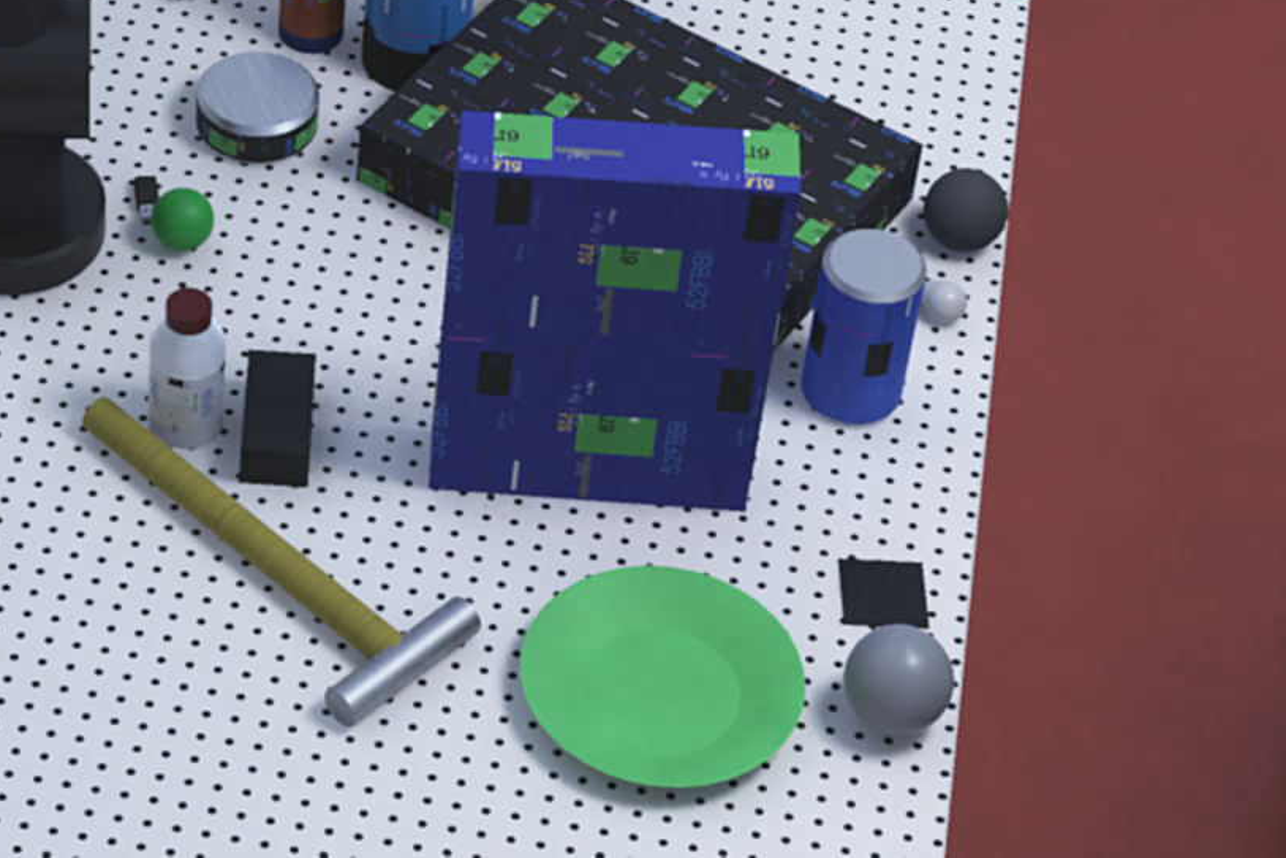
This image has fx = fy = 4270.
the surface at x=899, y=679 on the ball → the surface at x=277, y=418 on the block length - 0.43 metres
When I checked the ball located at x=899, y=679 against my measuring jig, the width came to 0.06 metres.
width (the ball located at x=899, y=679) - 0.06 metres
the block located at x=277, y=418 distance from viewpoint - 2.53 metres
